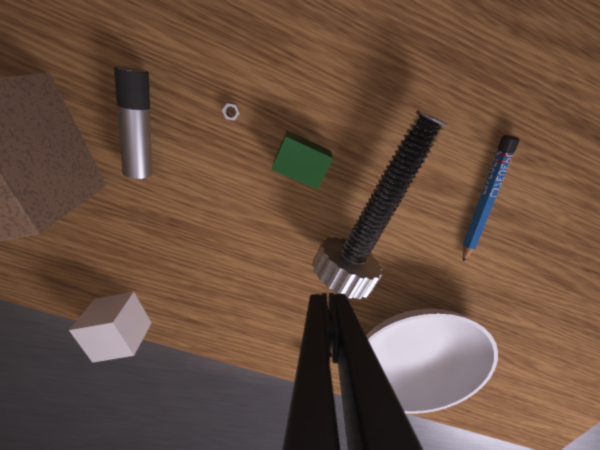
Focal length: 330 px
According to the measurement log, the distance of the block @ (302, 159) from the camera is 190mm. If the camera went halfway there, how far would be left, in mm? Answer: 95mm
